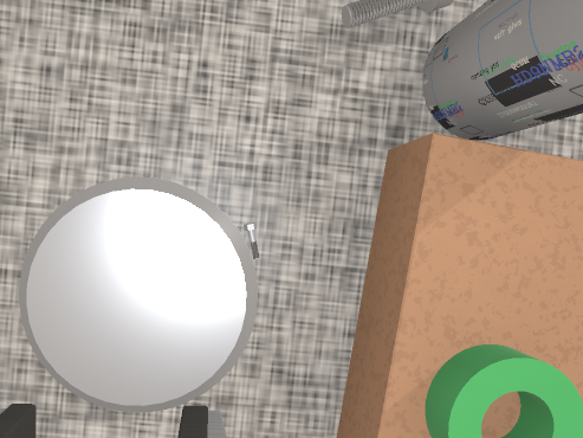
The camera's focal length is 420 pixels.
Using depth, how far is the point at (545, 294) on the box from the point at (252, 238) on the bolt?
0.143 m
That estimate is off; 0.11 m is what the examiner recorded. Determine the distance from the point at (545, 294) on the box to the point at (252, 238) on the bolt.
0.11 m
